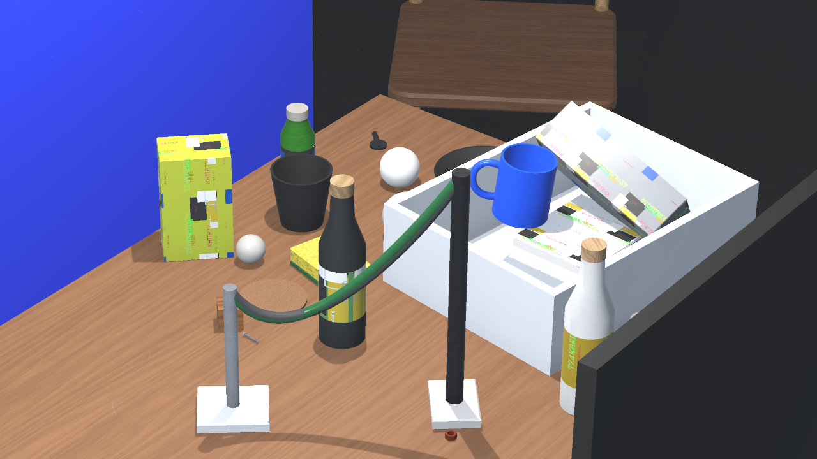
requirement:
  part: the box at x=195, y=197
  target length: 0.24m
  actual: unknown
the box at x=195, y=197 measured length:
0.17m.
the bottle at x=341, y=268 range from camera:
3.04m.
